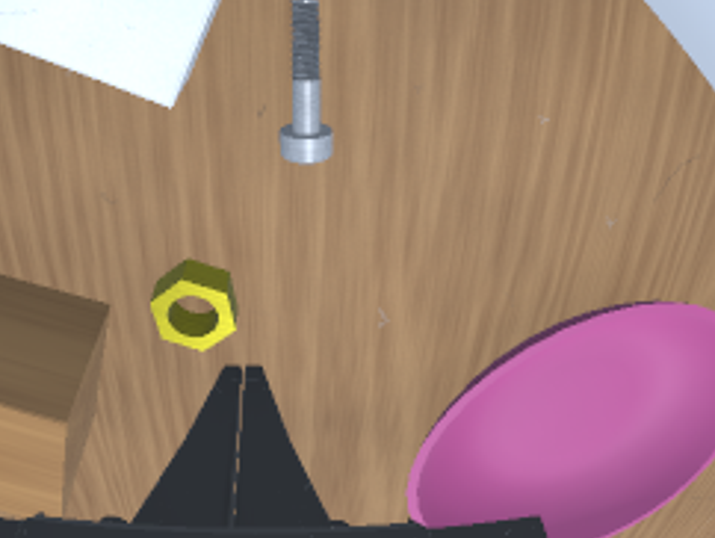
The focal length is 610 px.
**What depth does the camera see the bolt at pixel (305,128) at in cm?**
12.4cm

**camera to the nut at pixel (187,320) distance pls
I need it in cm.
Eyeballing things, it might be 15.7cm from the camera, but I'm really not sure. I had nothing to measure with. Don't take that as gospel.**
15.2cm

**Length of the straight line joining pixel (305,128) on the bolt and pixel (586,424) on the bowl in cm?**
13.9cm

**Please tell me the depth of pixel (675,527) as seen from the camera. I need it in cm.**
25.7cm

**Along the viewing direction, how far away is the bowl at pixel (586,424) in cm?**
19.3cm

